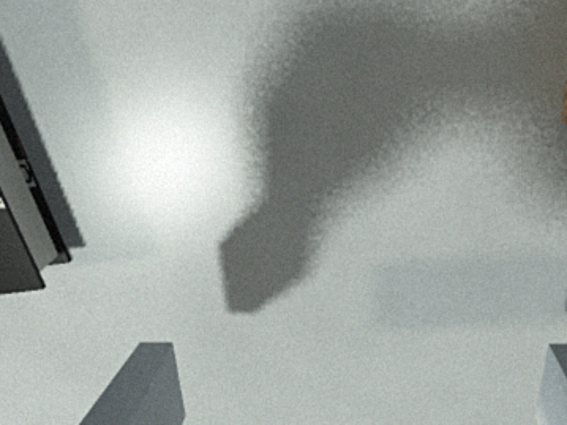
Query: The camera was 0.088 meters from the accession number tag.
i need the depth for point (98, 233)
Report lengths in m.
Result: Approx. 0.109 m.
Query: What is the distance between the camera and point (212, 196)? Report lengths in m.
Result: Approx. 0.103 m.
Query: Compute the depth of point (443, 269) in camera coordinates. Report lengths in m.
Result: Approx. 0.103 m.
